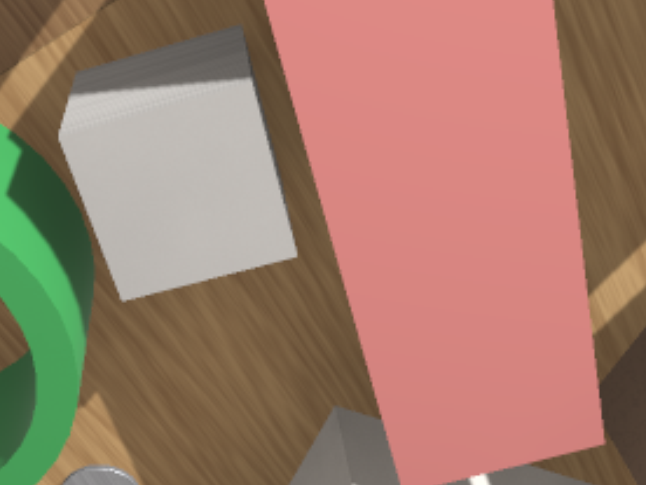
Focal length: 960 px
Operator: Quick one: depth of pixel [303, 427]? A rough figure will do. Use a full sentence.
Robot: Measured from the camera, pixel [303, 427] is 28 centimeters away.
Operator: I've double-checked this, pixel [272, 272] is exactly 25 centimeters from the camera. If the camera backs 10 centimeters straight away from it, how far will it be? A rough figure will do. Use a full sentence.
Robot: That comes to 35 centimeters.
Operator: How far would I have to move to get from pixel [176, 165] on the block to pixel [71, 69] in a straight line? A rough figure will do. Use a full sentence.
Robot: Going straight from pixel [176, 165] on the block to pixel [71, 69] covers 5 centimeters.
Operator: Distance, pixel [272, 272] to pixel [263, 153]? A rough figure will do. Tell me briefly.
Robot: Straight-line distance, pixel [272, 272] to pixel [263, 153]: 6 centimeters.
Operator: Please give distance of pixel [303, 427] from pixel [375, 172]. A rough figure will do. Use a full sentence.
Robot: Measured in 3D, the distance from pixel [303, 427] to pixel [375, 172] is 11 centimeters.
